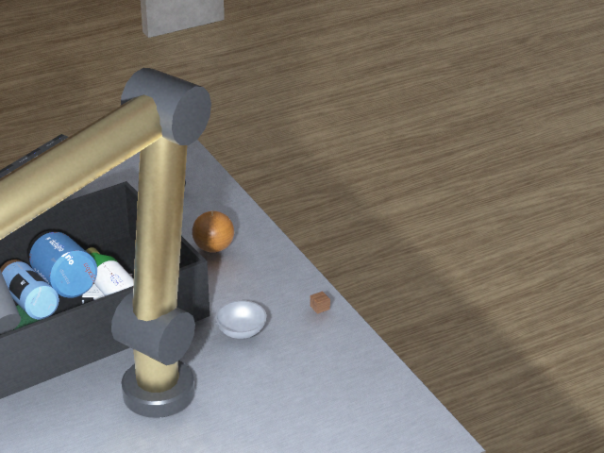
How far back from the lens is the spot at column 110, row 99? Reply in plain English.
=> Close to 15.2 ft.
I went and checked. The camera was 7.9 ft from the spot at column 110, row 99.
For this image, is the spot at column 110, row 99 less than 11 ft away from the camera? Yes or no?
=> Yes.
